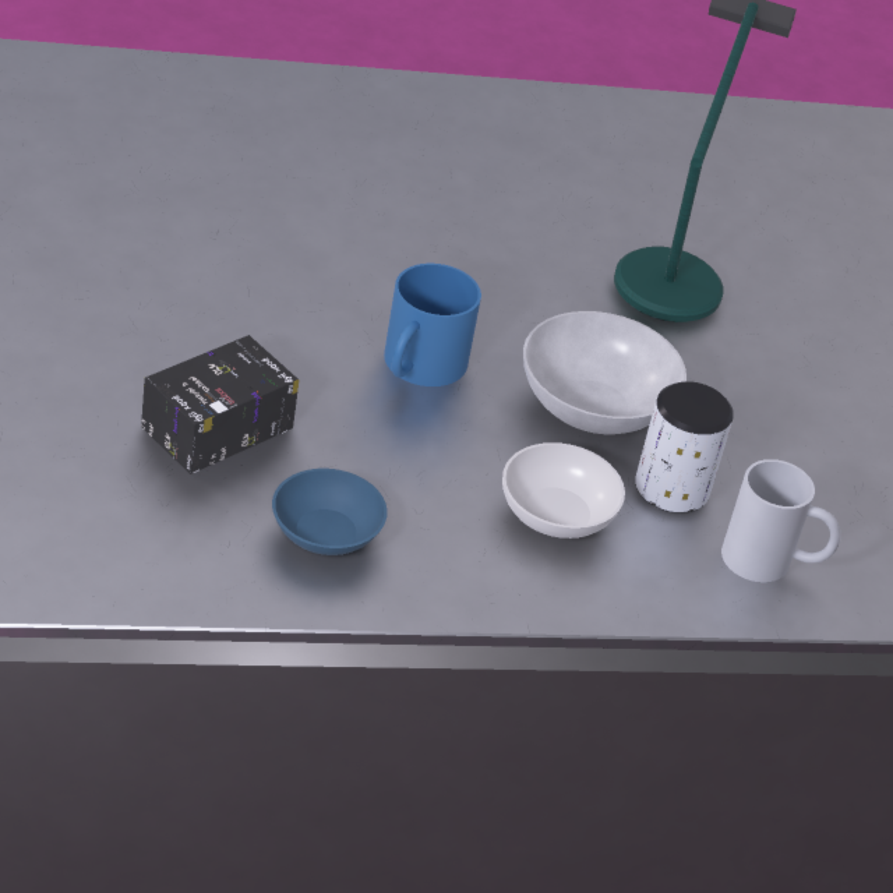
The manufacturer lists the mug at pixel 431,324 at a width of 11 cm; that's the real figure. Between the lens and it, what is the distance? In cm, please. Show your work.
Actual size = 11.0 cm, as given
Endpoints: (389, 317), (473, 331)
Size in pixels = √((473 - 389)² + (331 - 317)²) = 85 px
Focal length ≈ 2190 px
Distance = focal length × actual size / size in pixels = 2190 × 11.0 / 85 = 283.4 cm
